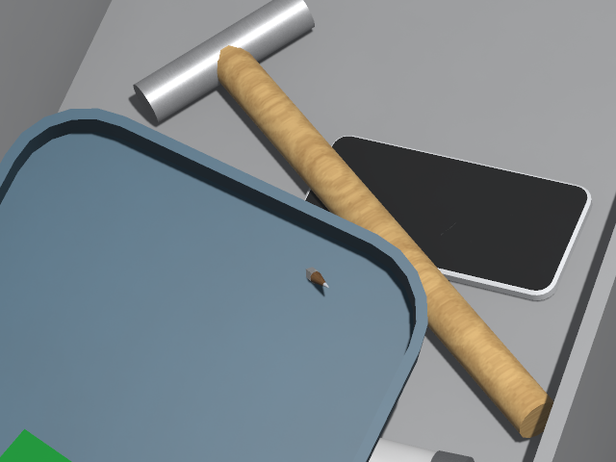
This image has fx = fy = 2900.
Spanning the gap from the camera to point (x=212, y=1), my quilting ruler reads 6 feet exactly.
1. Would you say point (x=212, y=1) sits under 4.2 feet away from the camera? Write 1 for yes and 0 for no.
0
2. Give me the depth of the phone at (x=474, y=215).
5.5 feet
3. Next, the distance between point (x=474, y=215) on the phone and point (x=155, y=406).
0.8 feet
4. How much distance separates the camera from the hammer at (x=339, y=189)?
5.5 feet
